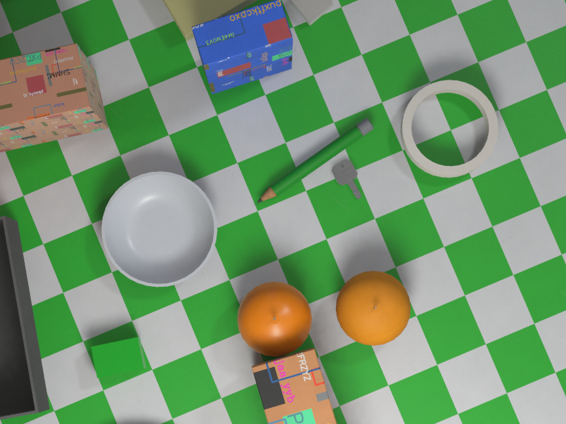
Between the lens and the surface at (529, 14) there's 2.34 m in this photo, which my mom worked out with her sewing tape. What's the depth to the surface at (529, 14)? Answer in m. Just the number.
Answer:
2.34
